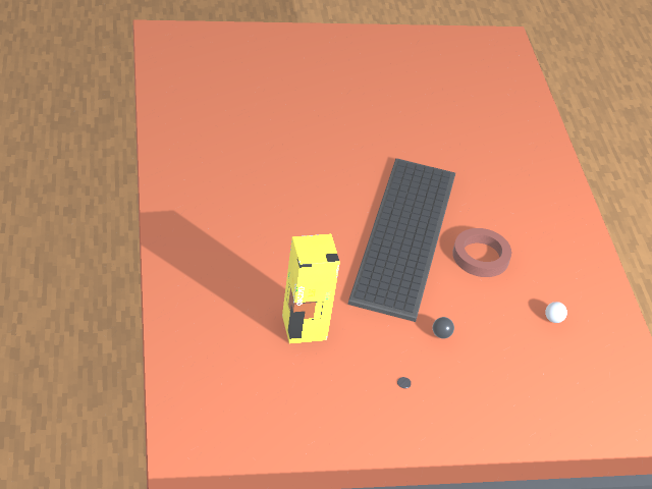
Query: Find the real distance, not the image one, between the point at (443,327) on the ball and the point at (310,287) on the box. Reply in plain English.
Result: Just about 28 cm.
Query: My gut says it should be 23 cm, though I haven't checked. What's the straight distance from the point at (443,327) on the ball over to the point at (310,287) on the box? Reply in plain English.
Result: ~28 cm
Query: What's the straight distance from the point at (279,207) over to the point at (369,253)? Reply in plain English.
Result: Straight line: 22 cm.
